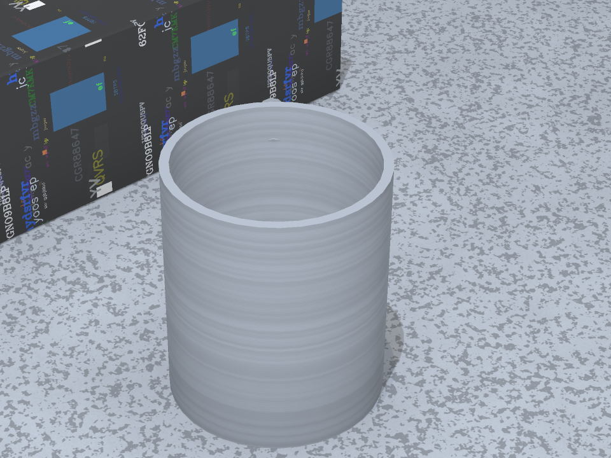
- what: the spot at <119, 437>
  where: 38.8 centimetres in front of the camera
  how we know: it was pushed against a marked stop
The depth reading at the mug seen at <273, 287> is 35.6 centimetres.
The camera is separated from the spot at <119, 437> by 38.8 centimetres.
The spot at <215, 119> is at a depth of 38.7 centimetres.
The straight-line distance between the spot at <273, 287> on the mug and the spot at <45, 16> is 14.7 centimetres.
